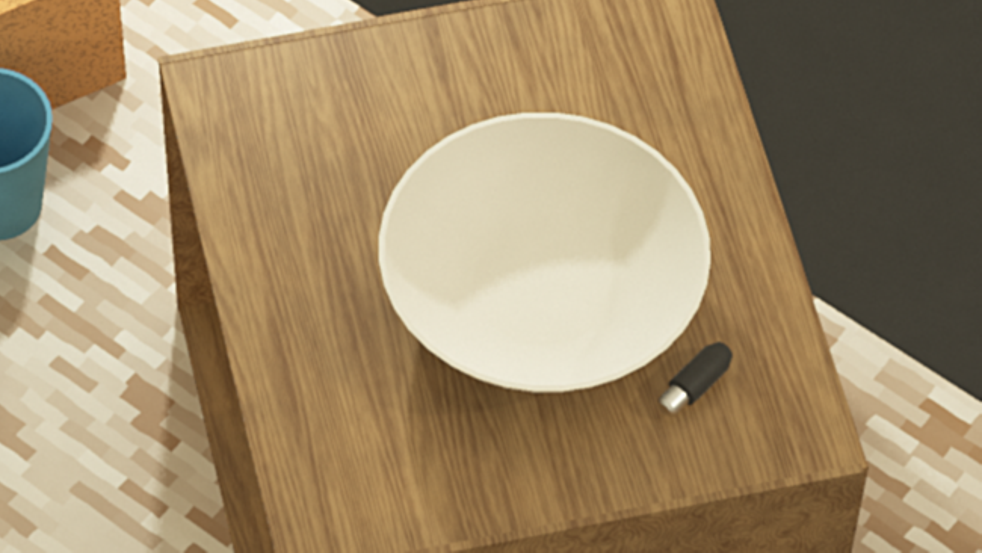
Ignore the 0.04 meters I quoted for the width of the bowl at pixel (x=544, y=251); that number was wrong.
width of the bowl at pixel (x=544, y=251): 0.18 meters
